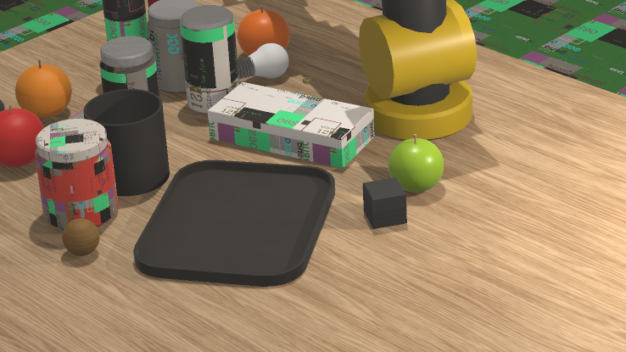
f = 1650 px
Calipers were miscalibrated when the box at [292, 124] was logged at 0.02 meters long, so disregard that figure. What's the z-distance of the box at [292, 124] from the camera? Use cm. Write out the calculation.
Actual size ≈ 19.3 cm
Endpoints: (210, 108), (369, 140)
Size in the image = √((369 − 210)² + (140 − 108)²) = 162 px
Distance from the camera = focal length × actual size ÷ size in the image = 1650 × 19.3 ÷ 162 = 196.6 cm
